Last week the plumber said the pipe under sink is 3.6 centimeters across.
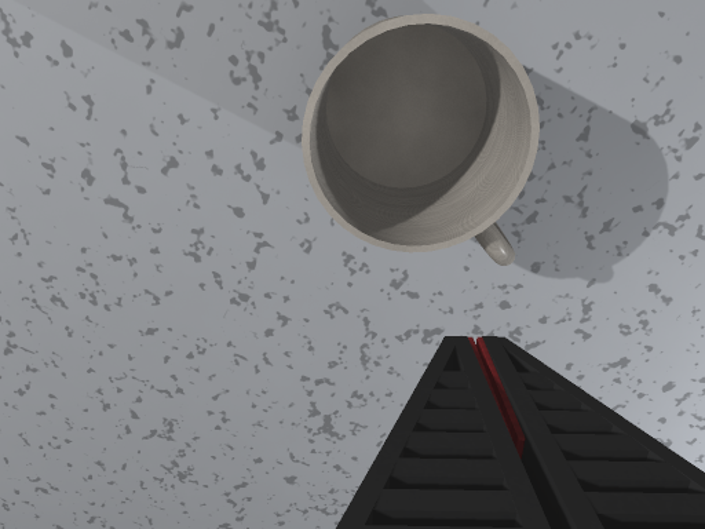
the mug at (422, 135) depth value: 25.8 centimeters
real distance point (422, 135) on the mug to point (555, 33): 8 centimeters
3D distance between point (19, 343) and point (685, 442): 48.2 centimeters
